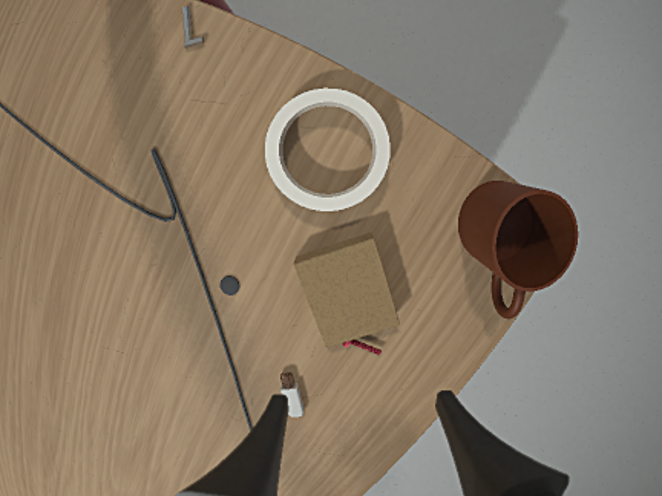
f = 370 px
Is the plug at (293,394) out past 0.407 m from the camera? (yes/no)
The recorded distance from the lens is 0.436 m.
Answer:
yes
